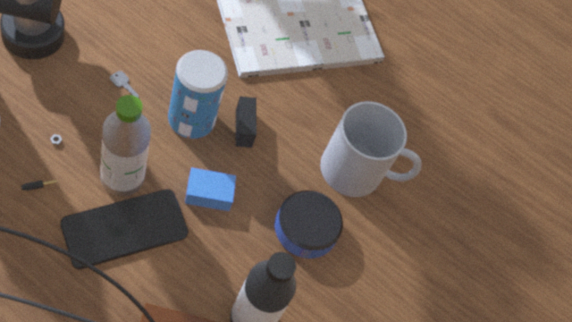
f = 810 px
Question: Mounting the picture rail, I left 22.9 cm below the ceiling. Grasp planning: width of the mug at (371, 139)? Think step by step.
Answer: Distance ≈ 107.8 cm
Edge pixels: (321, 163), (406, 133)
Apparent span = √((406 − 321)² + (163 − 133)²) = 90 px
True span = distance × apparent span ÷ focal length = 107.8 × 90 ÷ 810 = 12.0 cm
